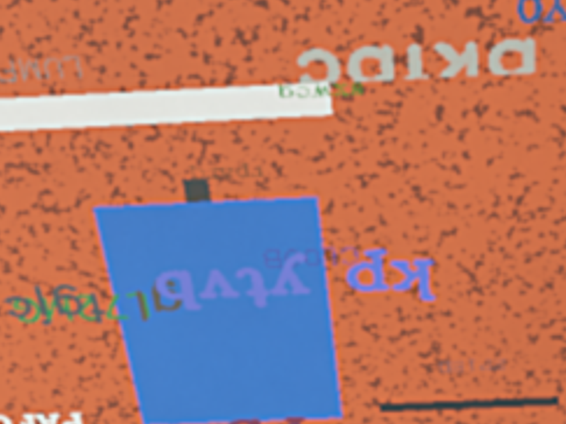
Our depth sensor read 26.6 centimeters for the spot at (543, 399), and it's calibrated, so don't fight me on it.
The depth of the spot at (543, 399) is 26.6 centimeters.
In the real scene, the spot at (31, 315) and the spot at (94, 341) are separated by 1.3 centimeters, point to point.
